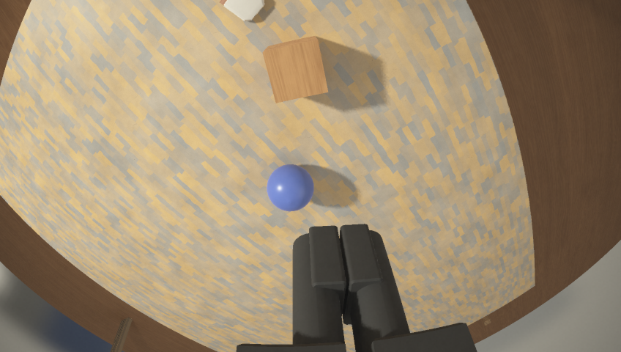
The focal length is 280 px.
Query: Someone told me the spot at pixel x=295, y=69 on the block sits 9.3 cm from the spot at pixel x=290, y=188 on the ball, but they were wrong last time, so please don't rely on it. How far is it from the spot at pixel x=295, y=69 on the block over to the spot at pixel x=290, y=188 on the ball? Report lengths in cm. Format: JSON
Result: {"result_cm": 15.2}
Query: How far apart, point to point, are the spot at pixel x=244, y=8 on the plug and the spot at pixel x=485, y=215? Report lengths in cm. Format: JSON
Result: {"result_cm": 56}
